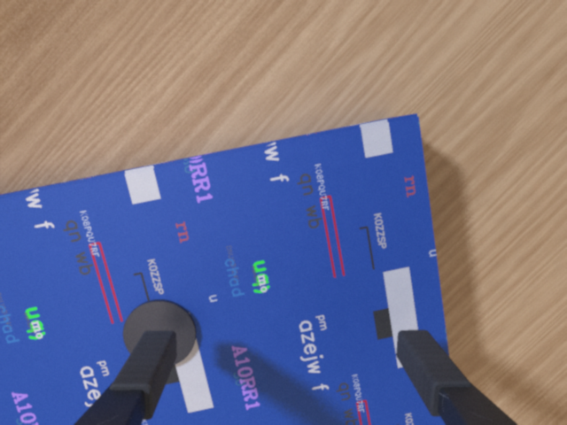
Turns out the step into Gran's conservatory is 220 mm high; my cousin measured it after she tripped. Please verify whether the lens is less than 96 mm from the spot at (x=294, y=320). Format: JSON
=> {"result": false}
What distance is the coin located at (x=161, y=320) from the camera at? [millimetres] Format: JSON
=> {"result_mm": 141}
